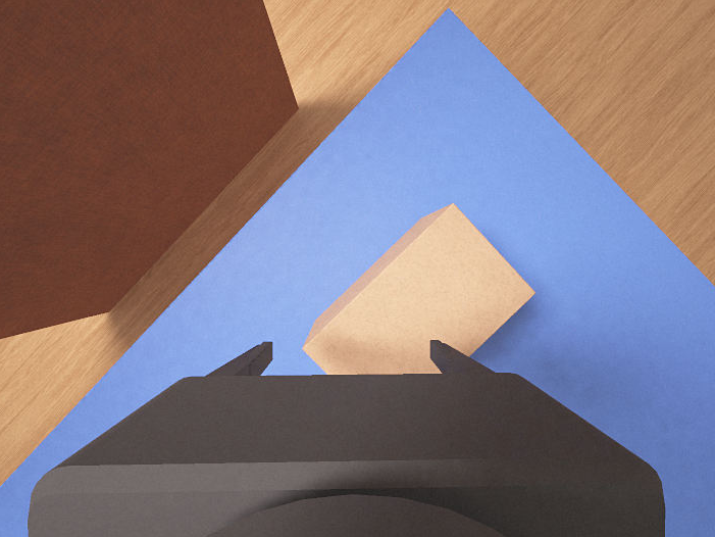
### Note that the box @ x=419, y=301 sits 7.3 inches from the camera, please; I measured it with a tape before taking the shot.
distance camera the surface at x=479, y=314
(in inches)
7.4

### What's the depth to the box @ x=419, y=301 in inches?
7.3

